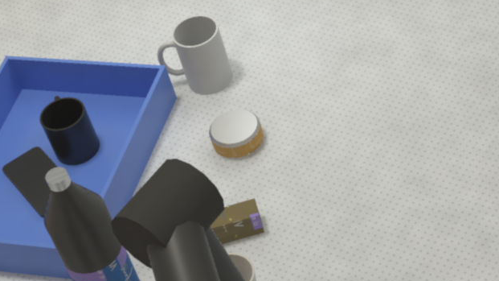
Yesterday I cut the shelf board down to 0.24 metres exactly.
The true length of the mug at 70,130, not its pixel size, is 0.12 metres.
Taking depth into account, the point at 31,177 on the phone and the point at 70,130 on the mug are 0.11 metres apart.
